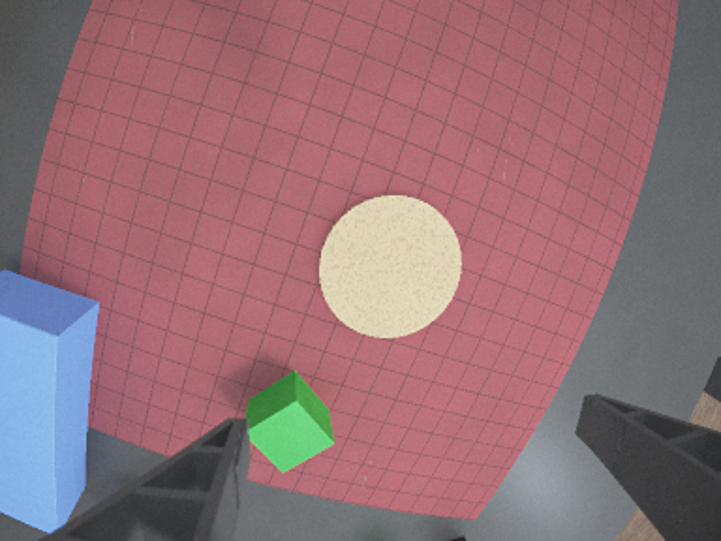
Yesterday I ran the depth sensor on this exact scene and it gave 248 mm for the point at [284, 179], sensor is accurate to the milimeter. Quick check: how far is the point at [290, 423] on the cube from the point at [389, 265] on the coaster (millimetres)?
Approximately 111 mm.
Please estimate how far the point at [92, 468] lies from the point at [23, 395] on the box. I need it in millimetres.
Approximately 120 mm.
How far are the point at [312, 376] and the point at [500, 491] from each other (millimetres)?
Approximately 206 mm.
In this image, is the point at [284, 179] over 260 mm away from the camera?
No.
